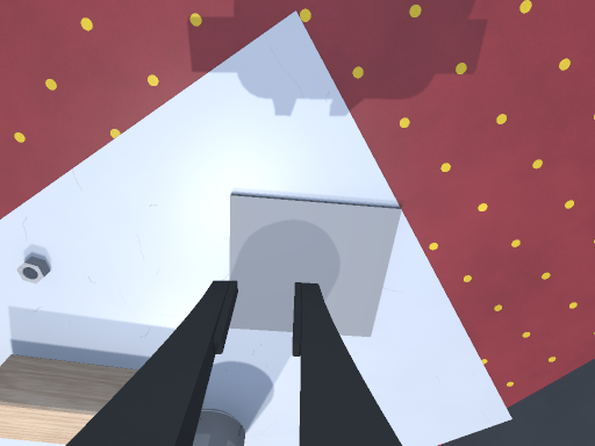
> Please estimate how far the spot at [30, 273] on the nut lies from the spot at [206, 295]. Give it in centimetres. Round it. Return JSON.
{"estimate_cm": 17}
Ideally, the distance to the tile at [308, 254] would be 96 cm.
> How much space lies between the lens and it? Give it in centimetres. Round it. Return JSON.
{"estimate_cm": 21}
